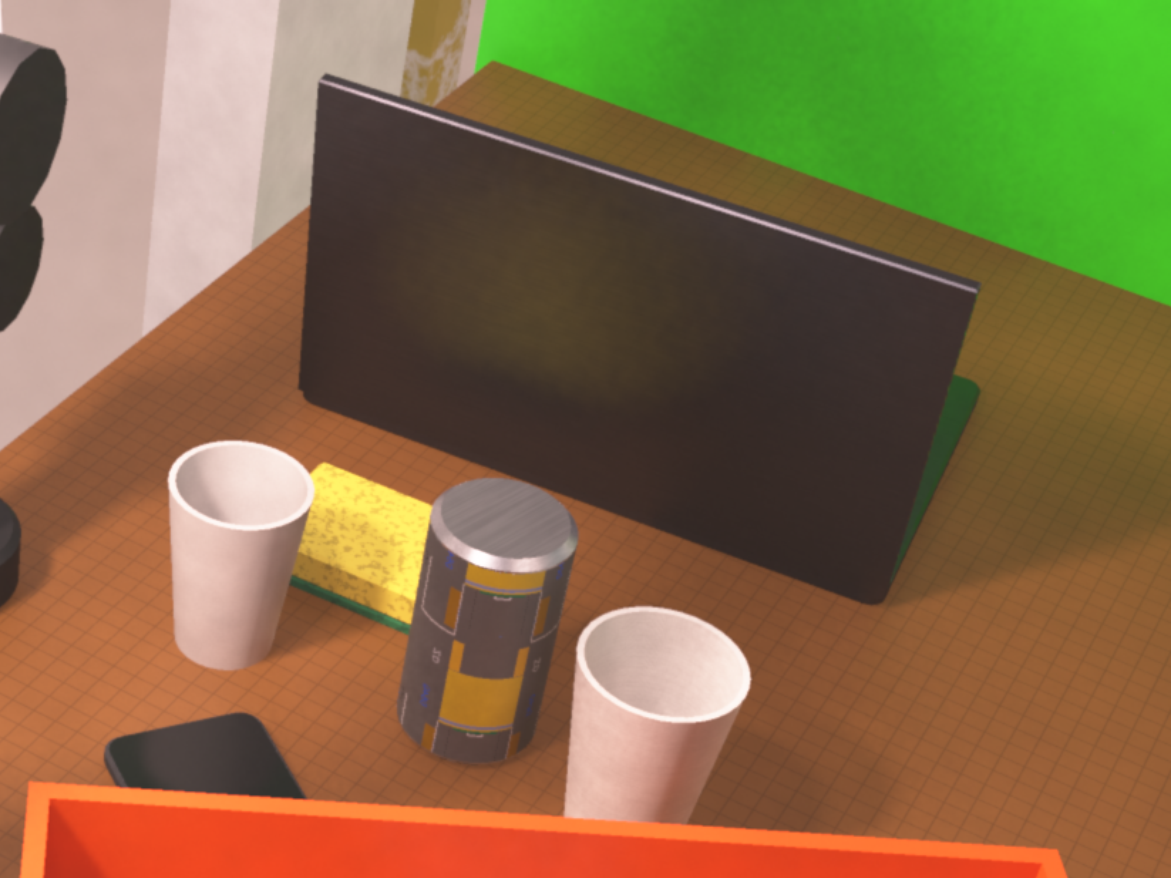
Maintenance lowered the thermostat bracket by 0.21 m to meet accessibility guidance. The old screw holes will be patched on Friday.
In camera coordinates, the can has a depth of 1.121 m.
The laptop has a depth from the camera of 1.261 m.
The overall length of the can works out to 0.133 m.
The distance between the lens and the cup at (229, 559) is 1.162 m.
